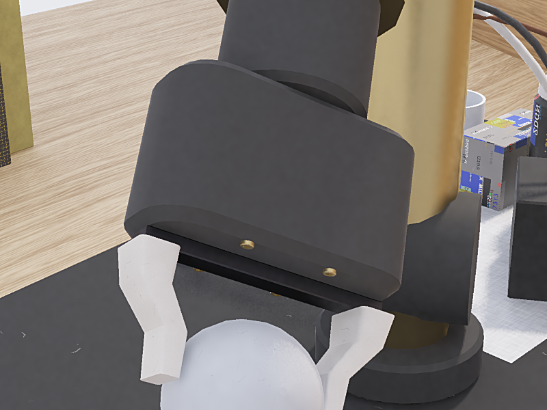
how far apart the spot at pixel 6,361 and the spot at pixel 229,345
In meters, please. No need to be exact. About 0.57 m.
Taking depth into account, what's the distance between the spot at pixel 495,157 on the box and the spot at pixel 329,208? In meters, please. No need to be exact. About 0.79 m.
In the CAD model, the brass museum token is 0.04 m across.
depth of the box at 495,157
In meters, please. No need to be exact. About 1.14 m.
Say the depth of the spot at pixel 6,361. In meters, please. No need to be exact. About 0.88 m.
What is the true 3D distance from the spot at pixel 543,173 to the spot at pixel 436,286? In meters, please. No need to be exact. About 0.27 m.
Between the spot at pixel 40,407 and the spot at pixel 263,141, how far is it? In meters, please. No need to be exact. About 0.51 m.
